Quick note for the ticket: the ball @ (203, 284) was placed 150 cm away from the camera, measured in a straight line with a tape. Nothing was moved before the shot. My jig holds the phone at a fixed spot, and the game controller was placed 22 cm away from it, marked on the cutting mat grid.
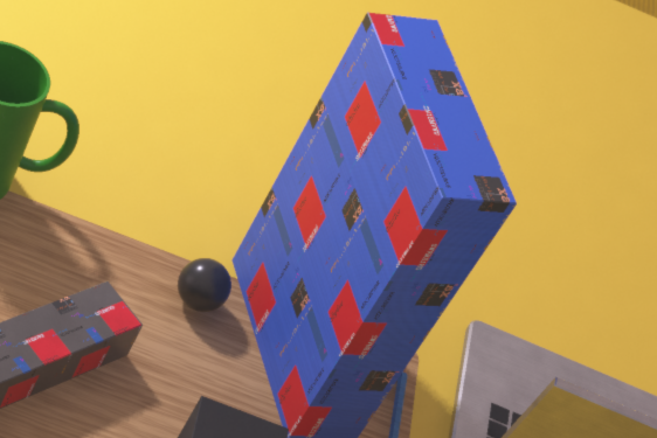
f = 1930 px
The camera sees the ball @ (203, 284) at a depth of 150 cm.
